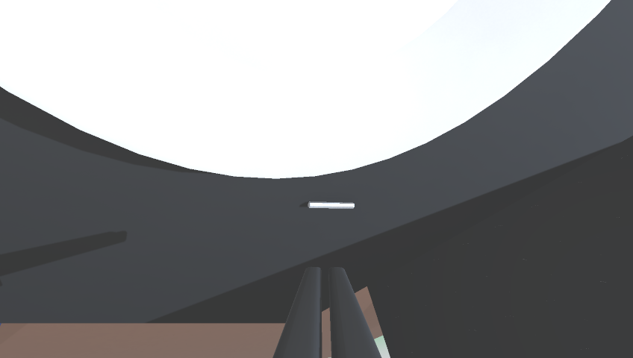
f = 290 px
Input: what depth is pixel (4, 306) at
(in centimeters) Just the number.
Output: 22.8
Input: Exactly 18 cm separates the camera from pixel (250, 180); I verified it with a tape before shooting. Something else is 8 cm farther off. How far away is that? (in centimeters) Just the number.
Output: 26
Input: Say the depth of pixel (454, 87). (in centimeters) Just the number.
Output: 14.1
